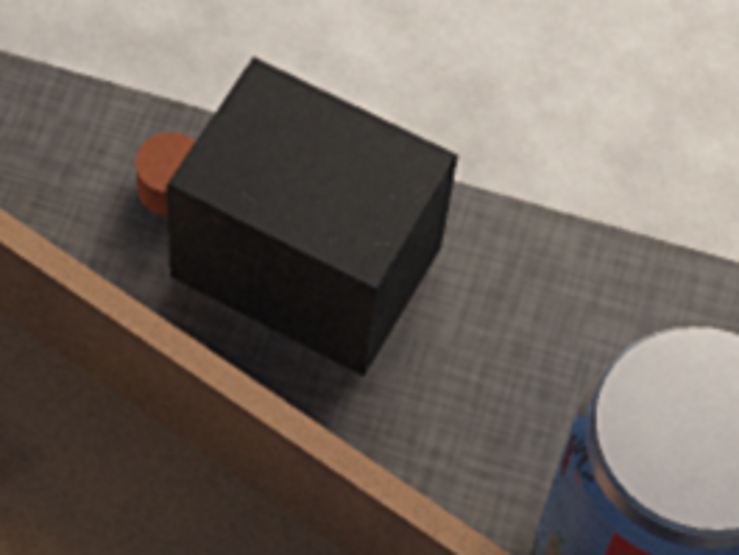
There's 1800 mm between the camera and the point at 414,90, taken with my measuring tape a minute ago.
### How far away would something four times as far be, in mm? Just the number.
7200

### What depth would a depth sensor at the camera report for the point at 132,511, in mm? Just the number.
898

